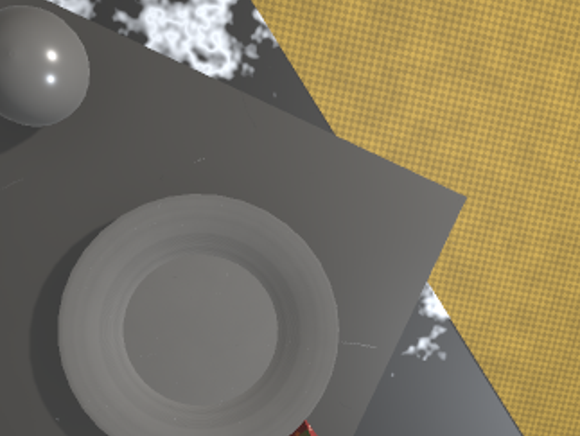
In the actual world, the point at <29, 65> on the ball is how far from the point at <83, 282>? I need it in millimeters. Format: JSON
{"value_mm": 136}
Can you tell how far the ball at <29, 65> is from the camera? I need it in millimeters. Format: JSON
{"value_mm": 336}
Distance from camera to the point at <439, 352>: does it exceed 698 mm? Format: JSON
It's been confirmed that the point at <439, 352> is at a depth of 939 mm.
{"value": true}
